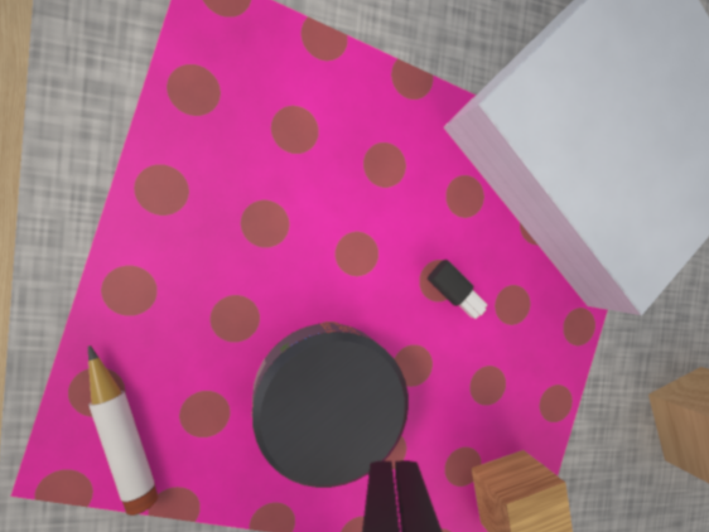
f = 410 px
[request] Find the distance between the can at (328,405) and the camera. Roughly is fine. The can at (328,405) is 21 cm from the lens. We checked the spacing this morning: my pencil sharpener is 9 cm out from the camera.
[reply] 21 cm.
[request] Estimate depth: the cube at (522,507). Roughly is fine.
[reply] Roughly 23 cm.
